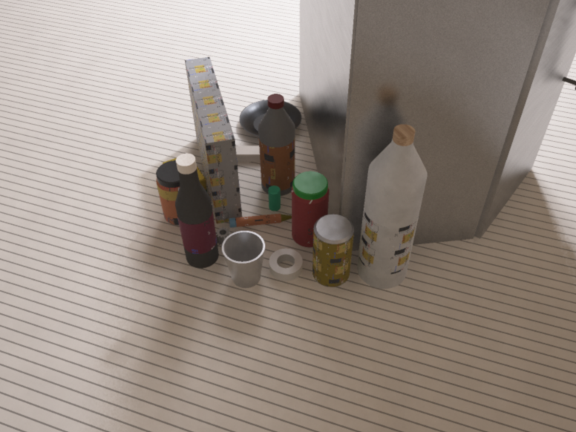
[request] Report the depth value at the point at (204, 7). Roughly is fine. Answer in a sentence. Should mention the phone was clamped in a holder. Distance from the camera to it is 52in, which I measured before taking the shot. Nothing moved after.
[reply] The point at (204, 7) is at a depth of 52in.
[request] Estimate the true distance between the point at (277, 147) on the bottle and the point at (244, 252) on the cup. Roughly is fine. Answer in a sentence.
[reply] As the crow flies, the point at (277, 147) on the bottle to the point at (244, 252) on the cup is 6in.
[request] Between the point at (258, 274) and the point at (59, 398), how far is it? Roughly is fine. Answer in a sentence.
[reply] The 3D distance between the point at (59, 398) and the point at (258, 274) comes to 11in.
